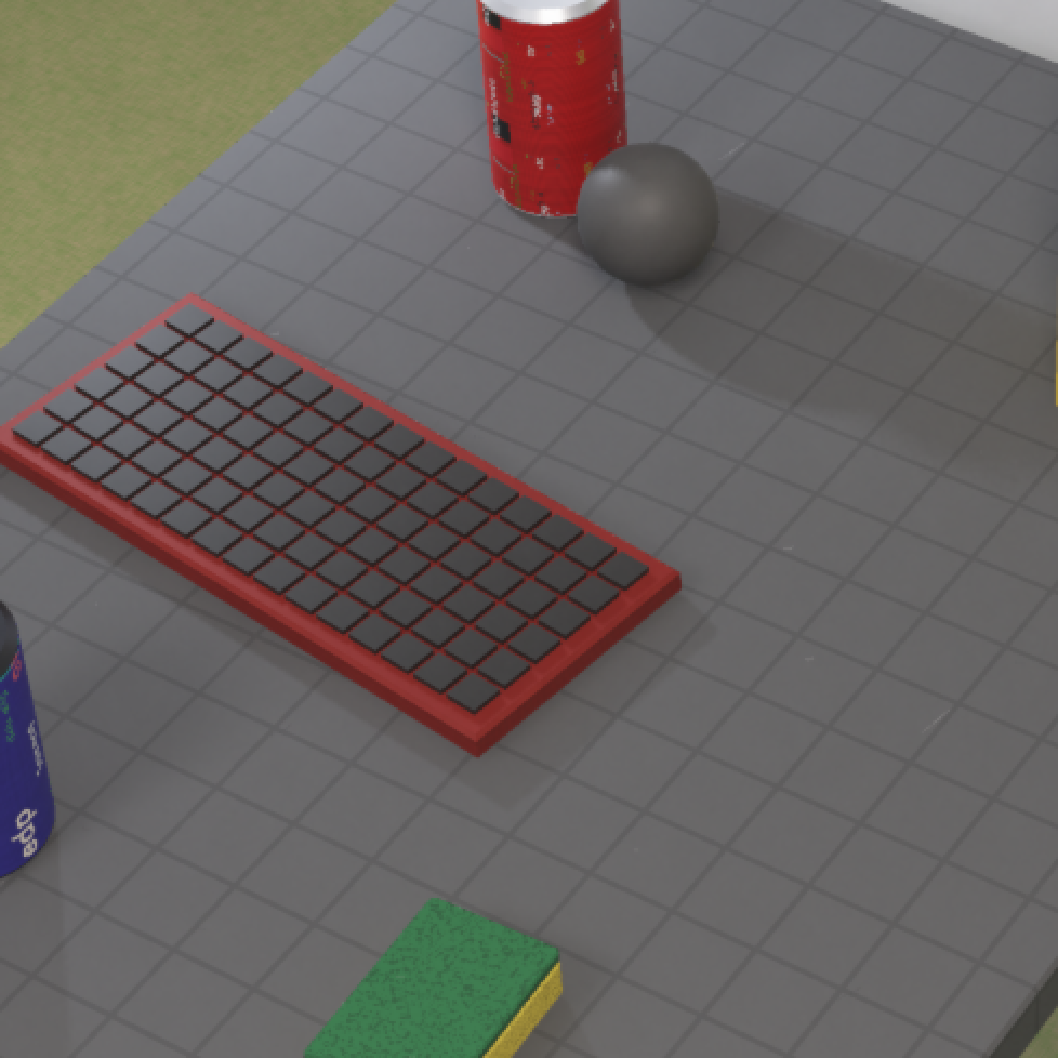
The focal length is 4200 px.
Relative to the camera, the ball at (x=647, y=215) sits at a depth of 192 cm.
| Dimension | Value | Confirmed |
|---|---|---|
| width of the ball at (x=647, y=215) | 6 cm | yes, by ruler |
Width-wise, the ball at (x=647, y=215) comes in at 6 cm.
